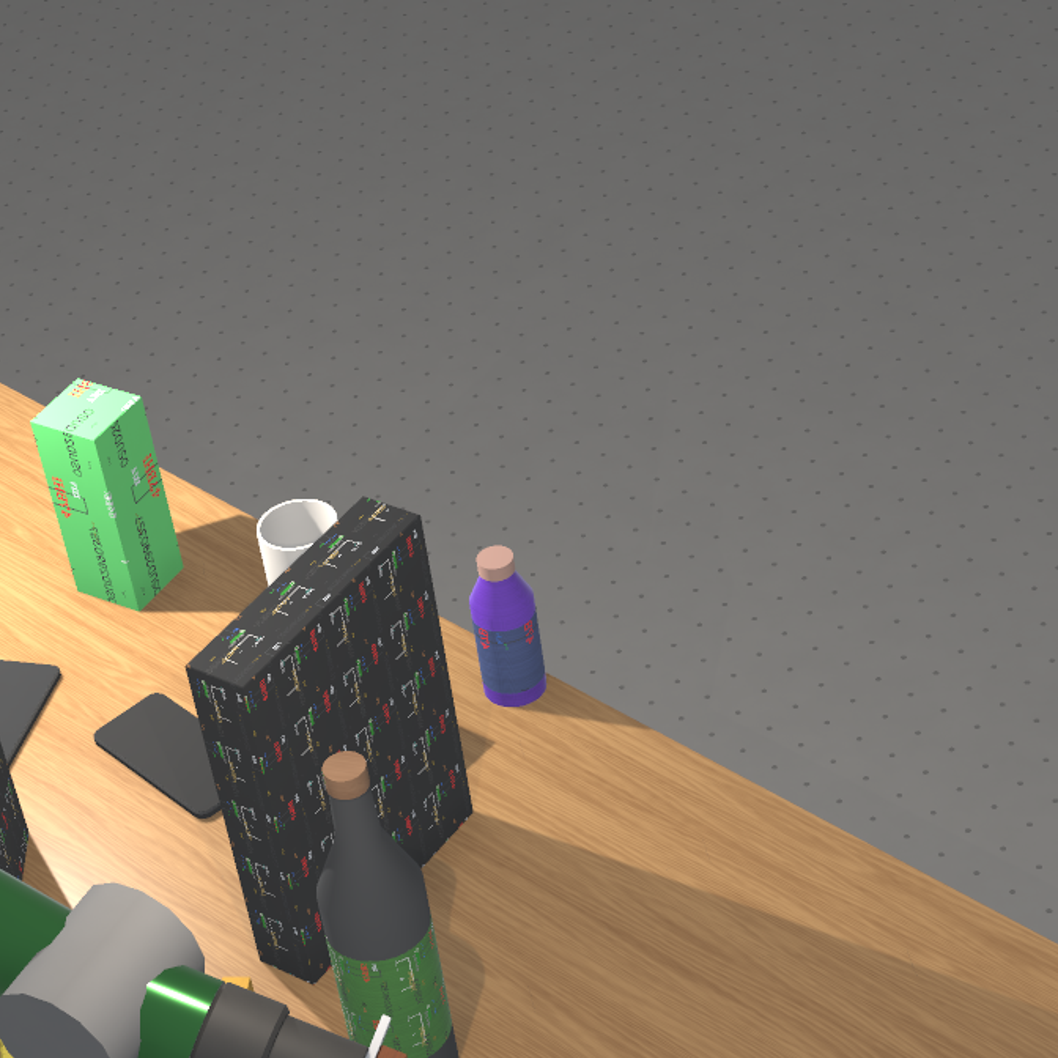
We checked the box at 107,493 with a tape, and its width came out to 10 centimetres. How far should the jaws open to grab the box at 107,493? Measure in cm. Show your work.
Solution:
Physical span ≈ 10.0 cm (your figure)
There's nothing to calculate: the width is 10.0 cm.
